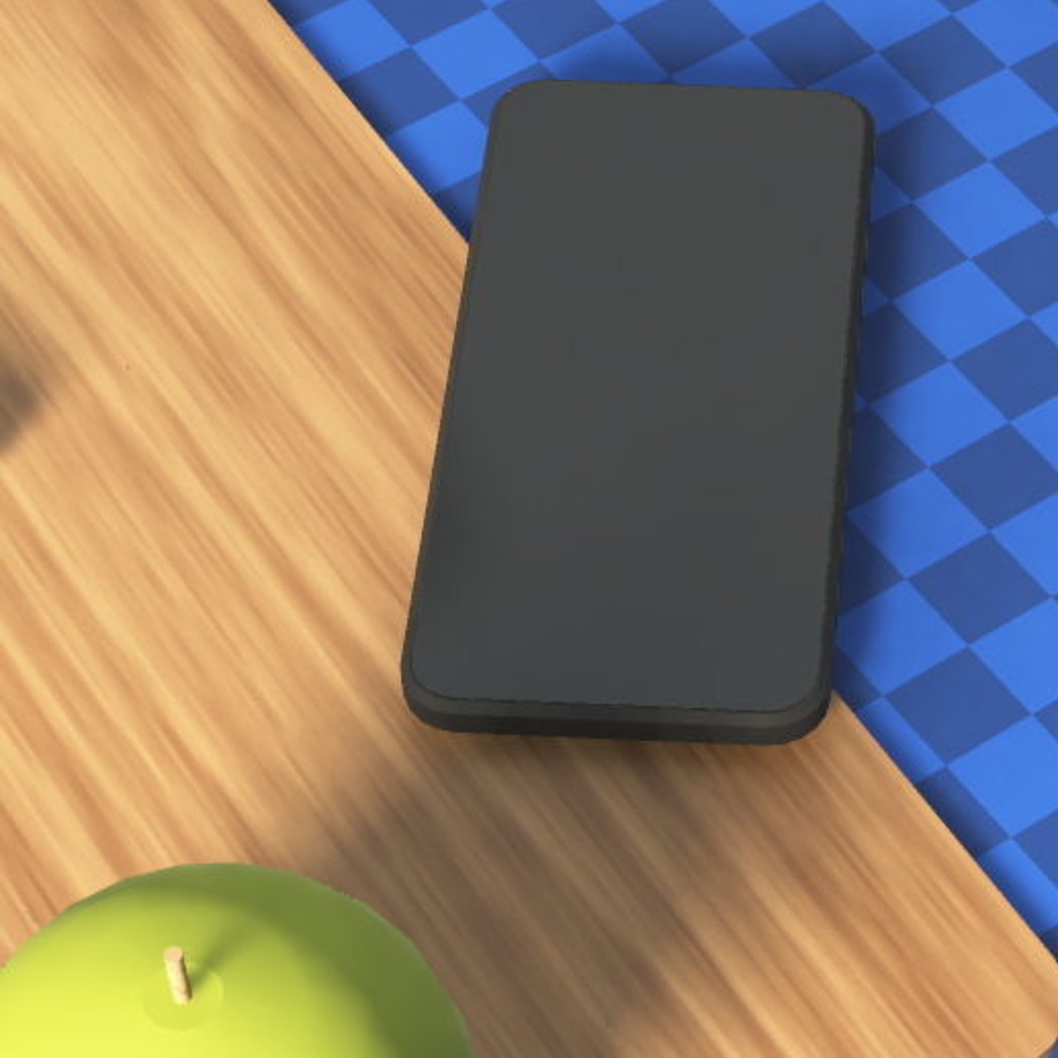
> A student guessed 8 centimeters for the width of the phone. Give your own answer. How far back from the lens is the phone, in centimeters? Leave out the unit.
71.8
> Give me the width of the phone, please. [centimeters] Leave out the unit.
7
